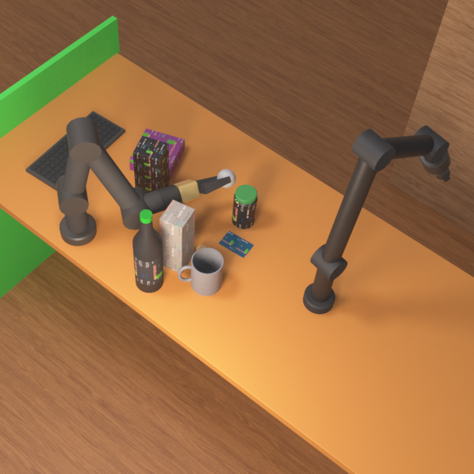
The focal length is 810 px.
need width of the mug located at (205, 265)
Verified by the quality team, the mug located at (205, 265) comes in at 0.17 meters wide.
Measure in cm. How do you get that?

Actual size = 17.0 cm (given)
There's nothing to calculate: the width is 17.0 cm.
